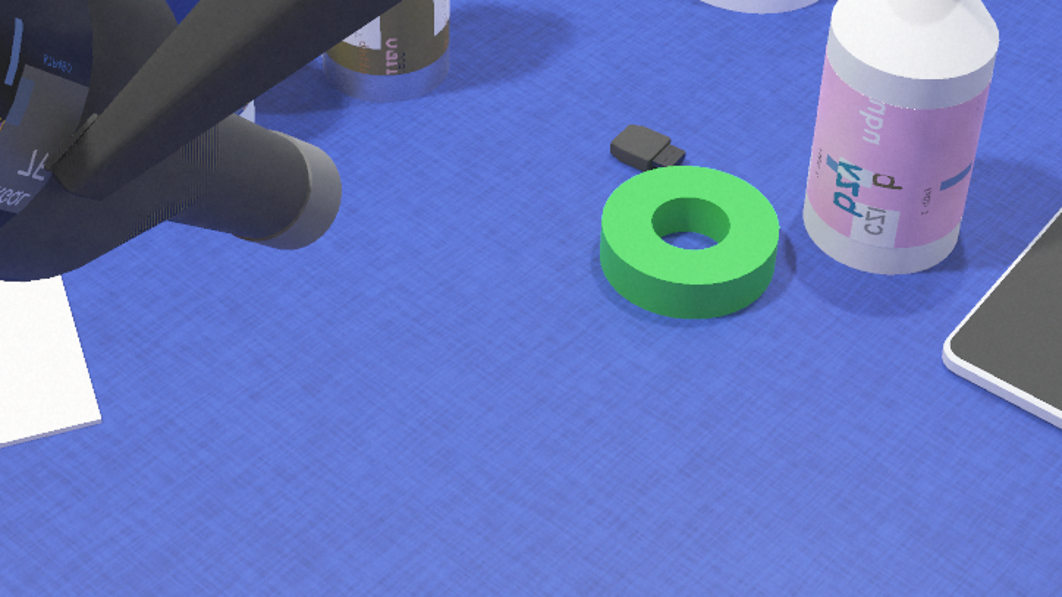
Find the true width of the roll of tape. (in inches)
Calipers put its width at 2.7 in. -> 2.7
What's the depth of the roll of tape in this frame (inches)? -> 30.3
